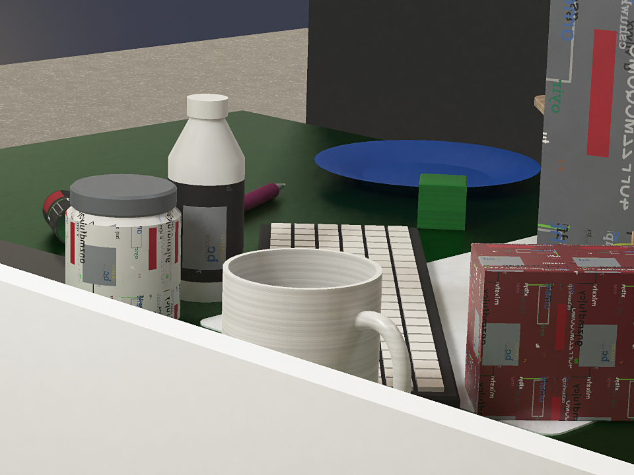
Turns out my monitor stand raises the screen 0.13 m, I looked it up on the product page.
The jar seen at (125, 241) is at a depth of 1.36 m.
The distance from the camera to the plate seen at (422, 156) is 1.96 m.
